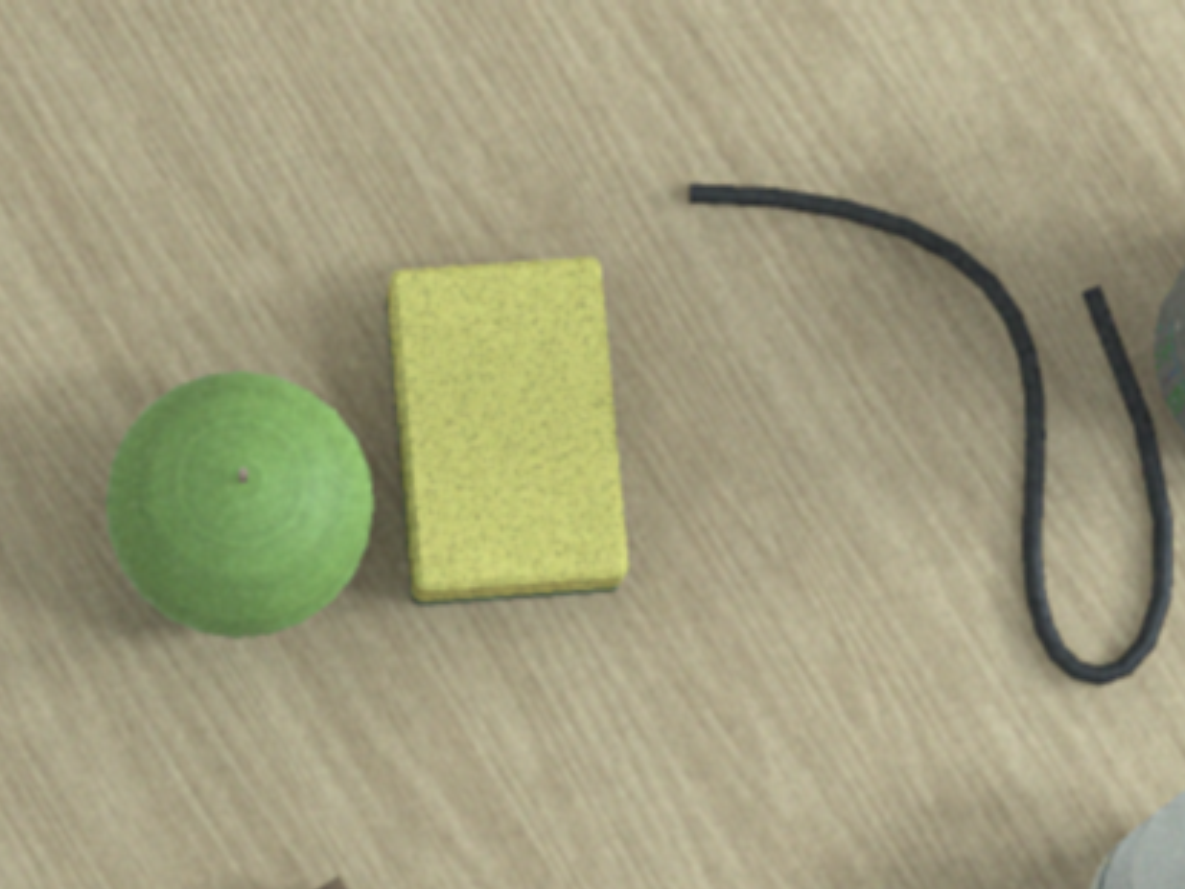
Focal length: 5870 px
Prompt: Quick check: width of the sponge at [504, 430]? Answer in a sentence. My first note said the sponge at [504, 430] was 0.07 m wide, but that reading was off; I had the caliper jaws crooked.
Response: That'd be about 0.06 m.

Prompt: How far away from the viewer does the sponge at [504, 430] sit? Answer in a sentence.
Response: I'd estimate 1.69 m.

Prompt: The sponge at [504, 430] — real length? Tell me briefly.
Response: Looks like 0.1 m.

